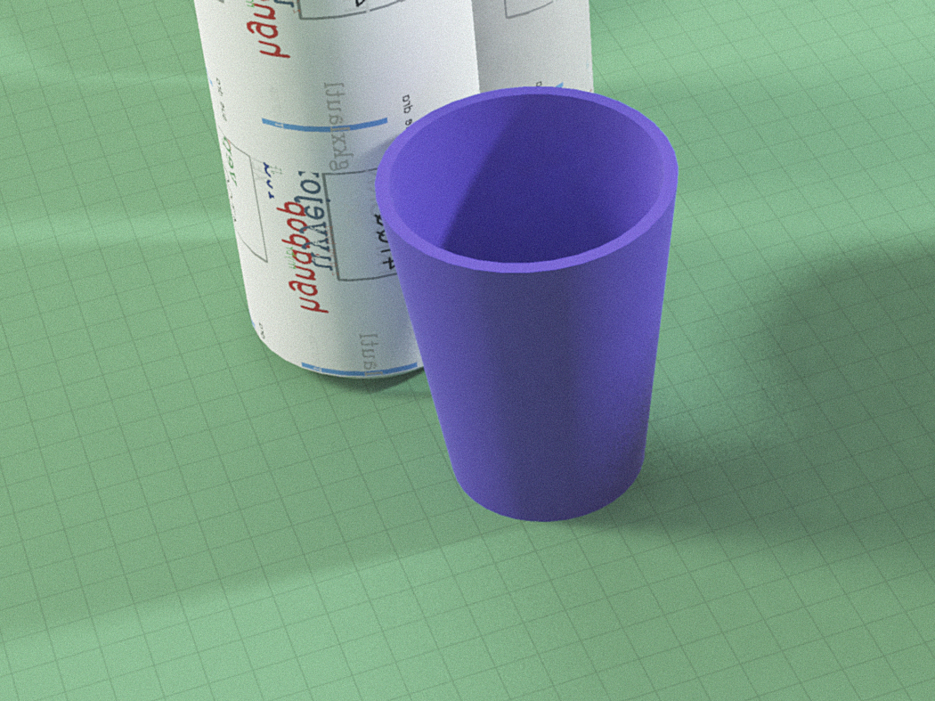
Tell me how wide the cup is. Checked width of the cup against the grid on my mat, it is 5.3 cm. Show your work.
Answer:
Real span ~ 5.3 cm, as given
There's nothing to calculate: the width is 5.3 cm.
